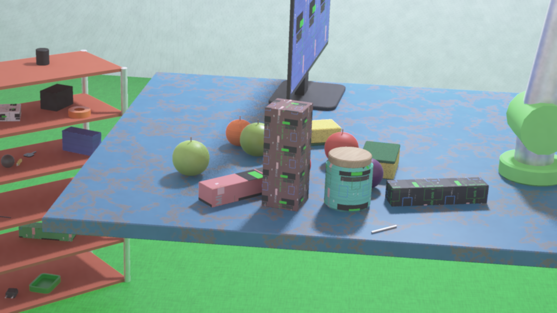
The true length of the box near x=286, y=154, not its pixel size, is 0.2 metres.
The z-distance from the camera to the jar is 1.88 metres.
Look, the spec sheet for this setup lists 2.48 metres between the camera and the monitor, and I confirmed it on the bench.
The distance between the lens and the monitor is 2.48 metres.
